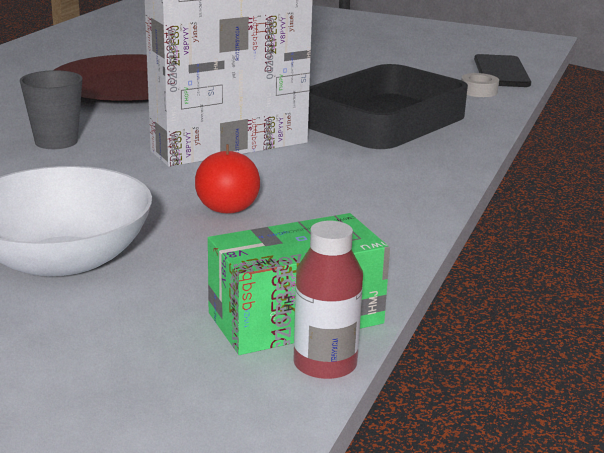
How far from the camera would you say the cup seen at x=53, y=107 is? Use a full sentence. Relative to the camera, the cup seen at x=53, y=107 sits at a depth of 108.5 cm.
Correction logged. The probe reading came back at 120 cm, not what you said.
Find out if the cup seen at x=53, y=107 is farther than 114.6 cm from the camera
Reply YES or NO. YES.
